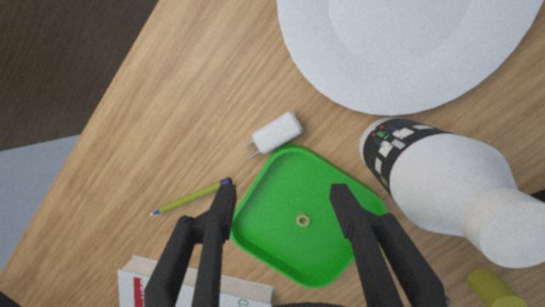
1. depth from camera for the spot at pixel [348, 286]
28.6cm
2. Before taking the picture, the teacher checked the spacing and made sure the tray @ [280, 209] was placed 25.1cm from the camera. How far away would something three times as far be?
75.3cm
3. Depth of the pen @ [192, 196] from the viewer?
25.3cm
